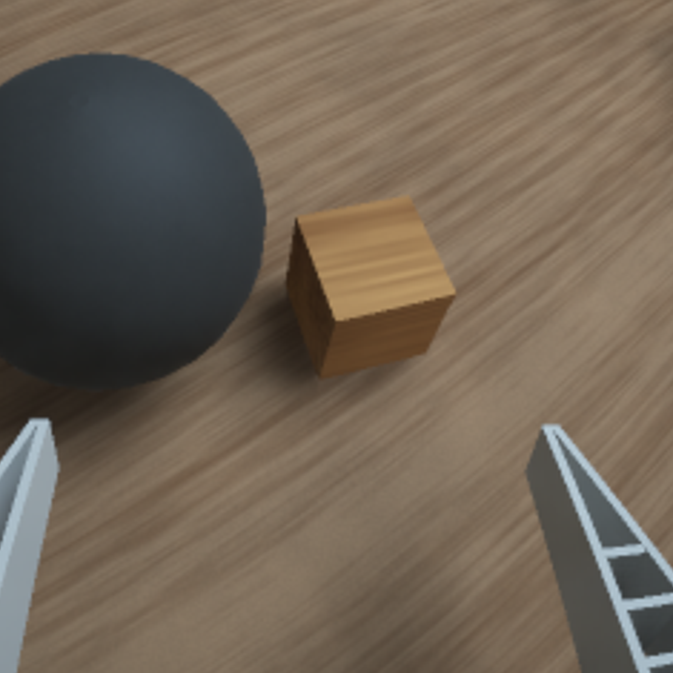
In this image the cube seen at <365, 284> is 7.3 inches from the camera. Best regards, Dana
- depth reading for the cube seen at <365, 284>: 7.3 inches
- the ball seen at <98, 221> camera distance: 5.4 inches
